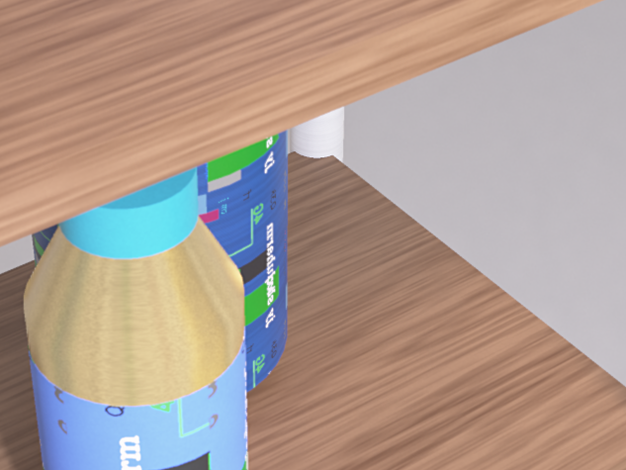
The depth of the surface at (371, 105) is 2422 mm.
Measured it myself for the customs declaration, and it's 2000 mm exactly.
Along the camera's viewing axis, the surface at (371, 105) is 2000 mm out.
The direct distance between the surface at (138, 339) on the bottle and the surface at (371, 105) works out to 1713 mm.
